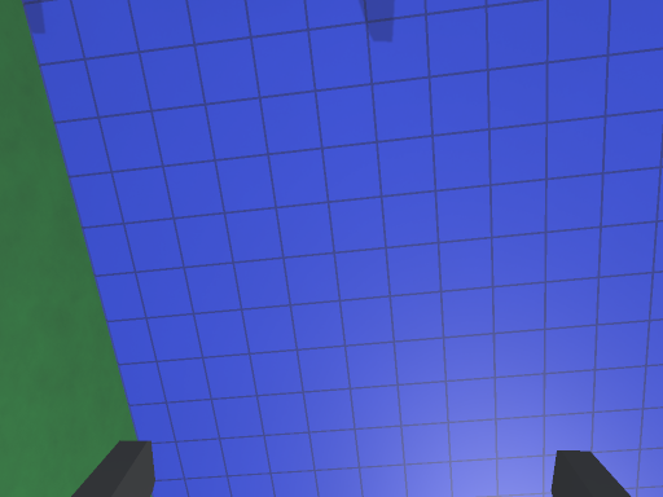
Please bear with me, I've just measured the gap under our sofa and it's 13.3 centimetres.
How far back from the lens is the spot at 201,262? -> About 16.7 centimetres.
